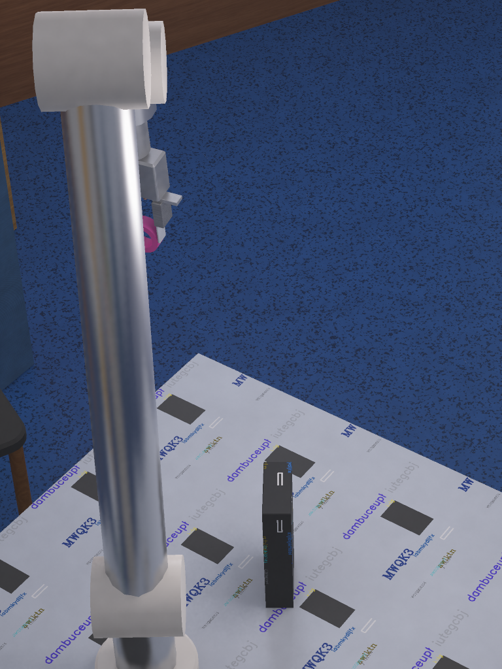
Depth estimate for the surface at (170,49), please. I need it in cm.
497
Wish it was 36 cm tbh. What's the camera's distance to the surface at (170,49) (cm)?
497
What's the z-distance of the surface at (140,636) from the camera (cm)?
209
